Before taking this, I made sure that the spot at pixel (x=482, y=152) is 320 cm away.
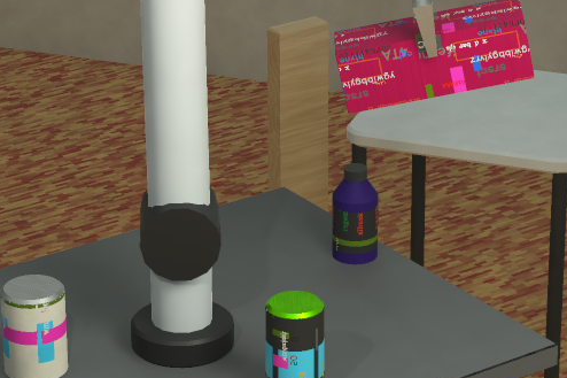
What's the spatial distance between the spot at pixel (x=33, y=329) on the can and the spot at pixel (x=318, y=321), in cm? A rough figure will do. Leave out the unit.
24
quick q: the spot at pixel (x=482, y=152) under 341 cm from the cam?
Yes.
